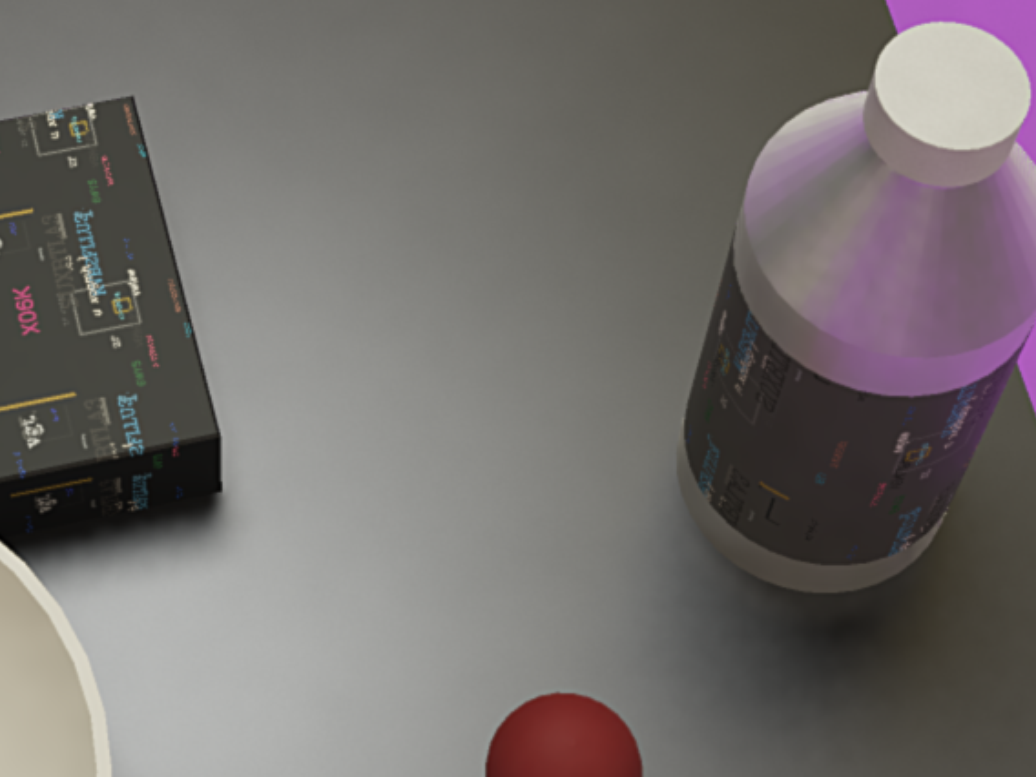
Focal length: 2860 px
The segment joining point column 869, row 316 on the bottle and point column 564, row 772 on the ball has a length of 120 mm.
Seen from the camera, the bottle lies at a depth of 575 mm.
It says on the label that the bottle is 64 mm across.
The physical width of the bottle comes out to 64 mm.
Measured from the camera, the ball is 616 mm away.
